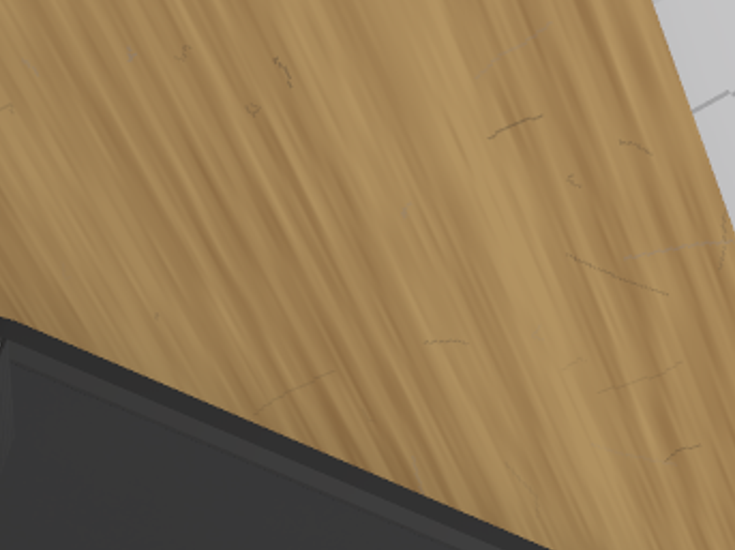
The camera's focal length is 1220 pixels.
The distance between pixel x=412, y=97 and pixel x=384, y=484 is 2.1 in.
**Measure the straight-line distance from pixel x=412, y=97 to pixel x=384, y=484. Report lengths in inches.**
2.1 in.

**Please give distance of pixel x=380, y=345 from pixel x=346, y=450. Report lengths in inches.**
Roughly 0.7 in.

